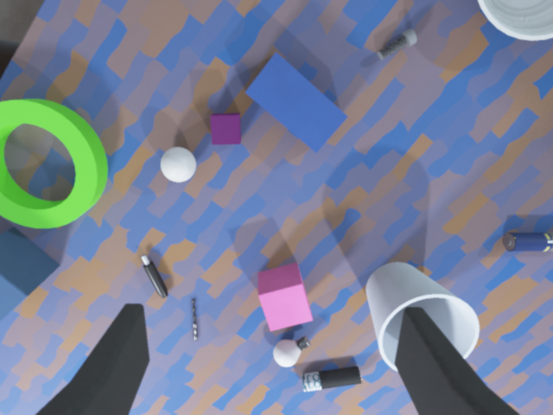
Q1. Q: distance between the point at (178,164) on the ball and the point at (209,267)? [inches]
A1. In the real scene, the point at (178,164) on the ball and the point at (209,267) are separated by 4.7 inches, point to point.

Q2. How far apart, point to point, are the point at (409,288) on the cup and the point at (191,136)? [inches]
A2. A string stretched from the point at (409,288) on the cup to the point at (191,136) would measure 9.2 inches.

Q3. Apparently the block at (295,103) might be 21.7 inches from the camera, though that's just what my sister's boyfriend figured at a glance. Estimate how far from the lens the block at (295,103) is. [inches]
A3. The camera is separated from the block at (295,103) by 11.6 inches.

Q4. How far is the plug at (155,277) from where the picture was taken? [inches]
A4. Along the camera's viewing axis, the plug at (155,277) is 14 inches out.

